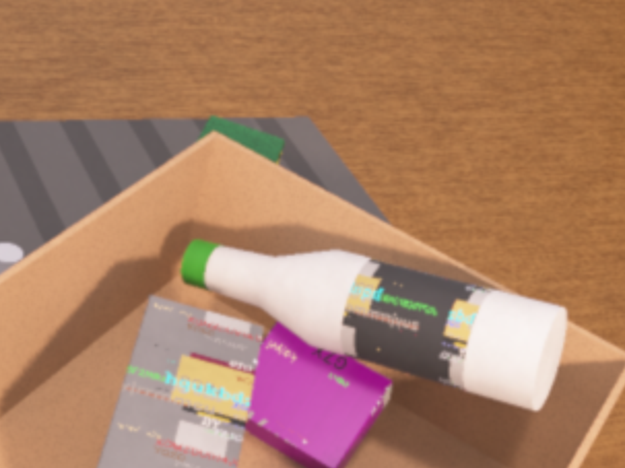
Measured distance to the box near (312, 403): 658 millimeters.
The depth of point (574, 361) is 666 millimeters.
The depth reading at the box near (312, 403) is 658 millimeters.
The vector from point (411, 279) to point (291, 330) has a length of 70 millimeters.
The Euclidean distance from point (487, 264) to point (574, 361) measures 1684 millimeters.
